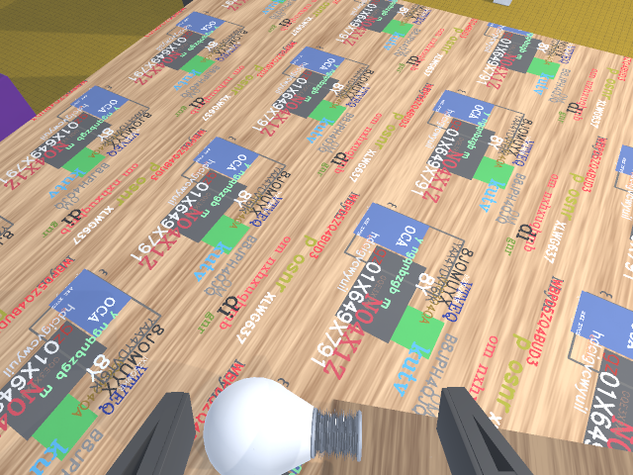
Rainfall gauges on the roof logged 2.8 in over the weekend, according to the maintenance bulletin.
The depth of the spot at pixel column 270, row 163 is 14.7 in.
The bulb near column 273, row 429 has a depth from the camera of 8.2 in.
